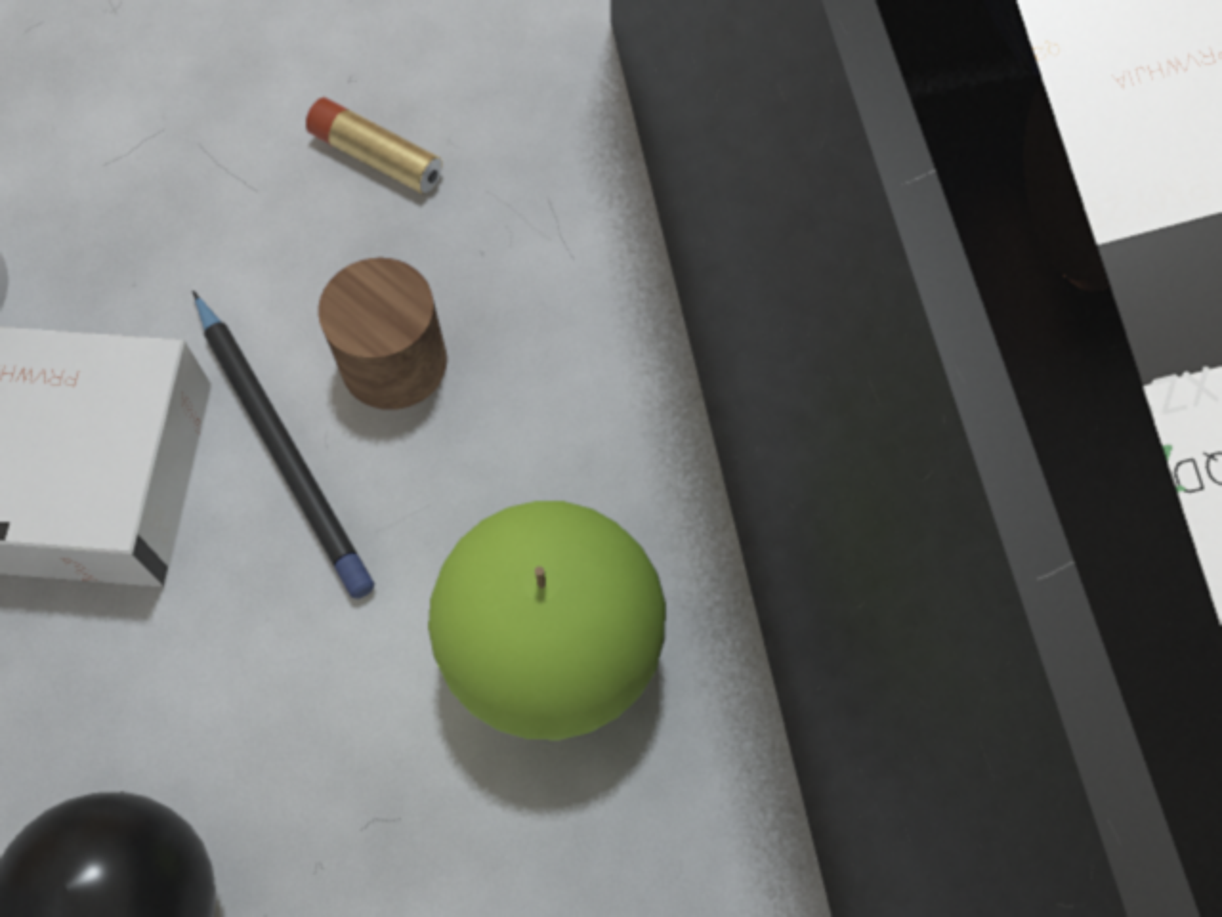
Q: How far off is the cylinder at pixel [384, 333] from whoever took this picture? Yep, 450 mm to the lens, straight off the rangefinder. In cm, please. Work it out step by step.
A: Depth: about 45.0 cm, as given
Answer: 45.0 cm
